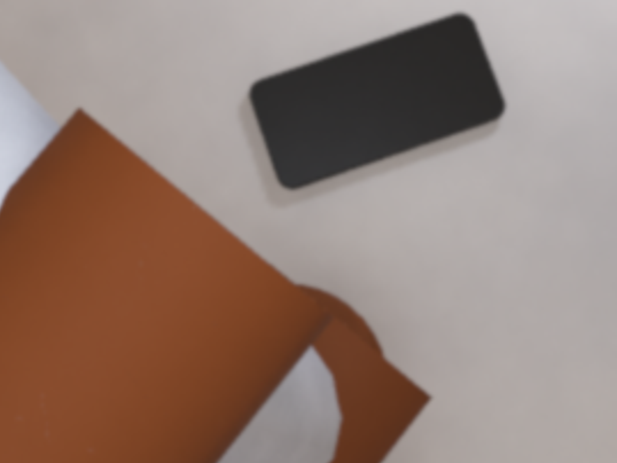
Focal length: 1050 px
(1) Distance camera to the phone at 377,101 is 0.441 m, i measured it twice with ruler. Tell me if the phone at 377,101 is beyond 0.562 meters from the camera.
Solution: No
